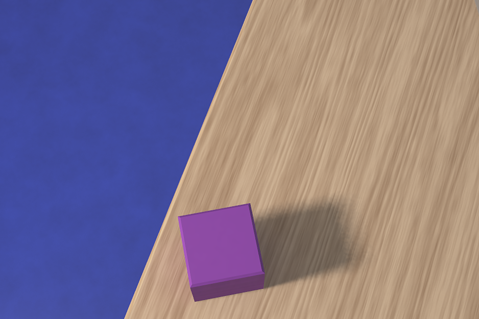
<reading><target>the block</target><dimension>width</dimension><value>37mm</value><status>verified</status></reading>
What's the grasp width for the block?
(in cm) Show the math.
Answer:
Real span ≈ 3.7 cm (as stated)
There's nothing to calculate: the width is 3.7 cm.
